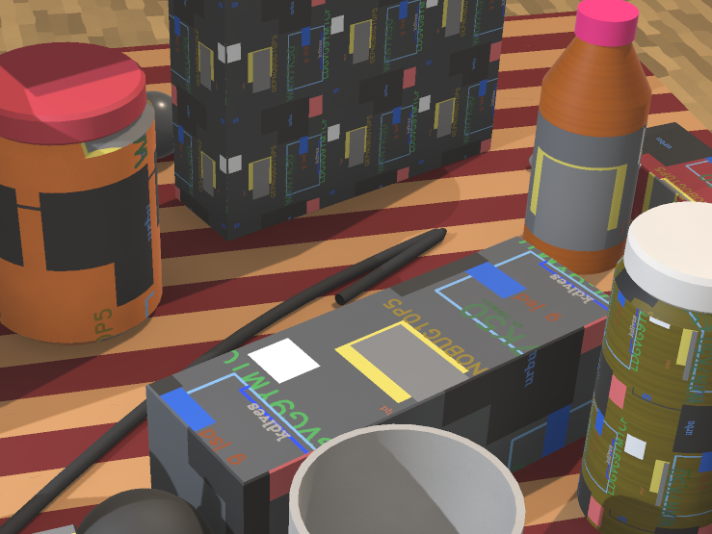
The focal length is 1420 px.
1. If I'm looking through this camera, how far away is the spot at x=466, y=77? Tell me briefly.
The camera sees the spot at x=466, y=77 at a depth of 32.4 inches.
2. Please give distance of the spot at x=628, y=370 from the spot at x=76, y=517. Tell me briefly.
A string stretched from the spot at x=628, y=370 to the spot at x=76, y=517 would measure 9.2 inches.
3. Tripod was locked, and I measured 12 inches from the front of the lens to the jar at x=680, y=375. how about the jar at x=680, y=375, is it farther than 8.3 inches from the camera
Yes.
